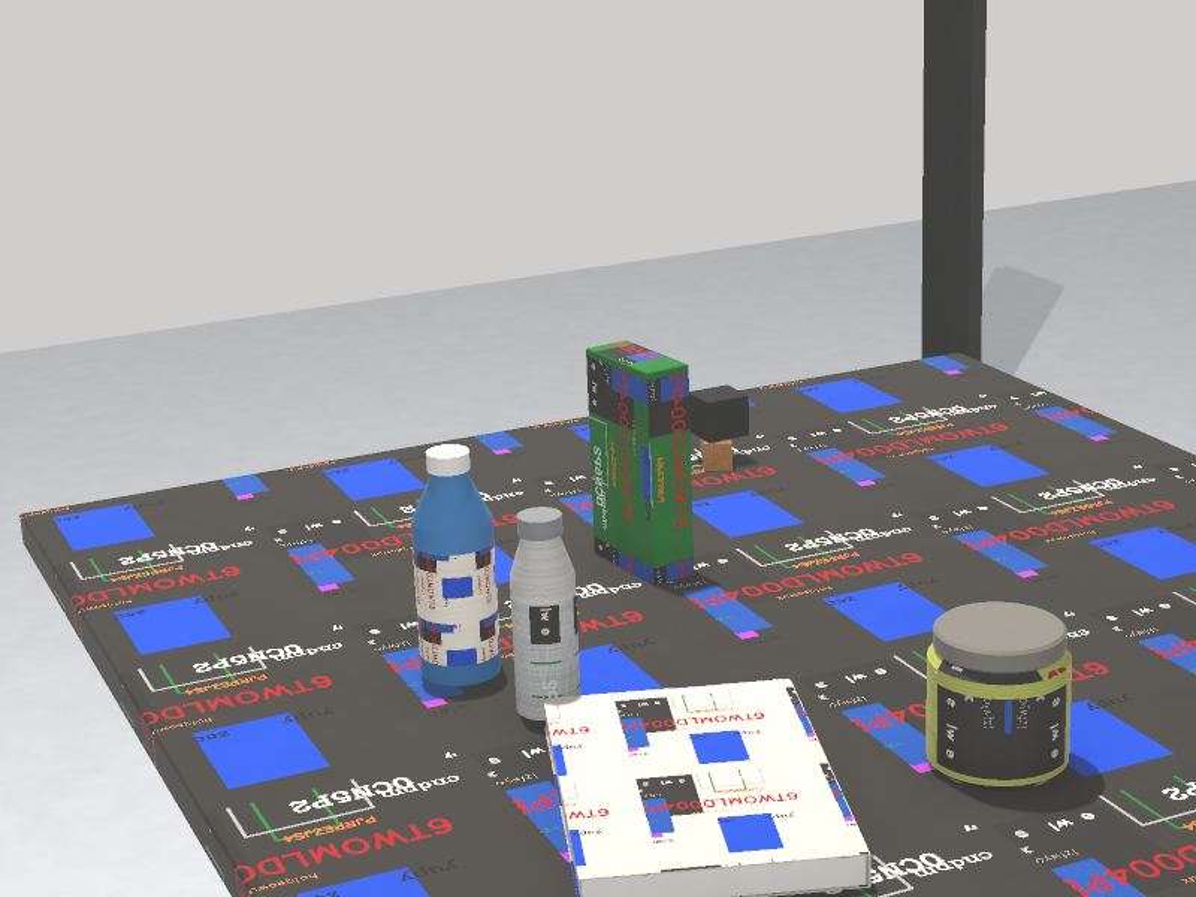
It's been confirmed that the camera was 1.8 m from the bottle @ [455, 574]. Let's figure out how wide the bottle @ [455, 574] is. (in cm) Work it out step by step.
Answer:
Depth ≈ 180.0 cm (from the question)
Opposite edges: (415, 567), (494, 562)
Span in pixels = sqrt((494 - 415)^2 + (567 - 562)^2) = 79 px
Focal length ≈ 2250 px
Actual span = depth * span in pixels / focal length = 180.0 * 79 / 2250 = 6.3 cm
